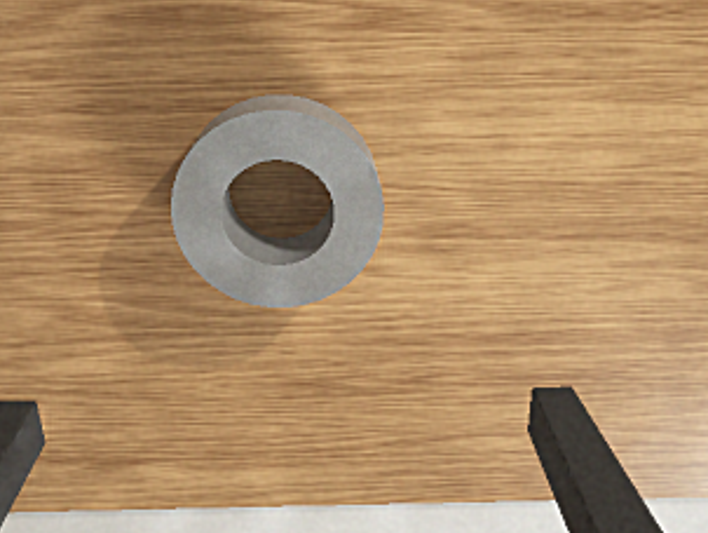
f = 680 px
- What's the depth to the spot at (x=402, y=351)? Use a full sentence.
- The distance from the camera to the spot at (x=402, y=351) is 9.3 inches.
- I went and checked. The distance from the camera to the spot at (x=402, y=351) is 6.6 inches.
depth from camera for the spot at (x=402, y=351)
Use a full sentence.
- Along the camera's viewing axis, the spot at (x=402, y=351) is 6.6 inches out.
